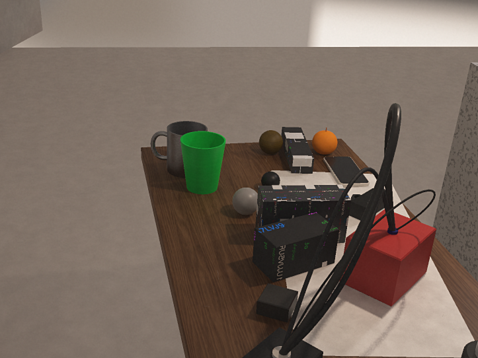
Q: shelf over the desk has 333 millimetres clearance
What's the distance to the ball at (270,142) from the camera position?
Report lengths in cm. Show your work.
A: True size: about 5.4 cm
Edges: (259, 142), (282, 142)
Size in the image = 282 - 259 = 23 px
Focal length: about 610 px
Depth = focal length * true size / size in the image = 610 * 5.4 / 23 = 143.2 cm
